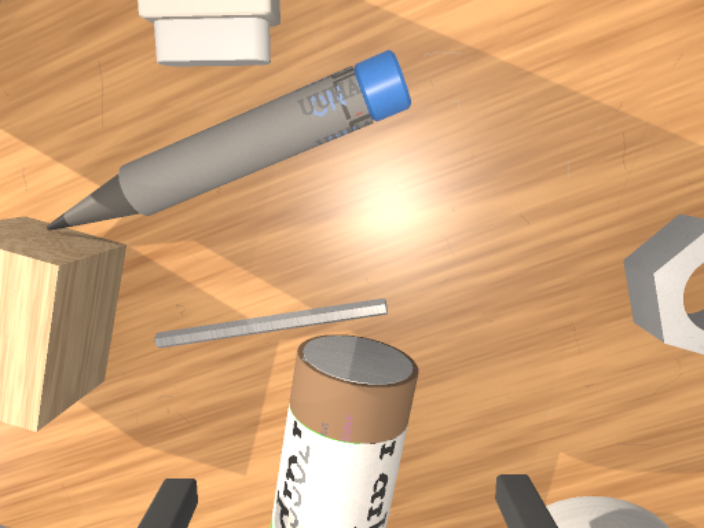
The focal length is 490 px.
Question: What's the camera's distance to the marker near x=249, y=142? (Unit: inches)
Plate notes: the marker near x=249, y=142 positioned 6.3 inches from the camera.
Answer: 6.3

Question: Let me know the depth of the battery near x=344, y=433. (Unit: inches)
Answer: 6

